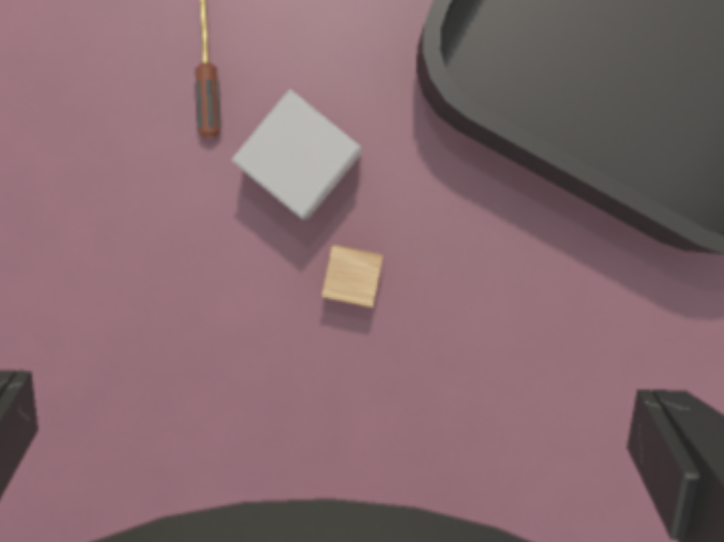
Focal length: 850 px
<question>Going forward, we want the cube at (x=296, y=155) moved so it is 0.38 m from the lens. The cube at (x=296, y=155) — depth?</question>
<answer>Close to 0.407 m.</answer>
